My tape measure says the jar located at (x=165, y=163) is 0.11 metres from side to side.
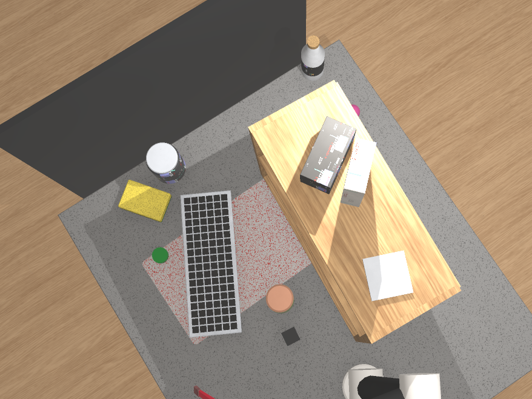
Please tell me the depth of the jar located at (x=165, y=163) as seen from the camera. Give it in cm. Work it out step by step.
Real size ≈ 11.0 cm (your figure)
Edges: (152, 172), (179, 153)
Size in pixels = √((179 - 152)² + (172 - 153)²) = 33 px
Focal length ≈ 850 px
Depth = focal length · real size / size in pixels = 850 · 11.0 / 33 = 283.3 cm
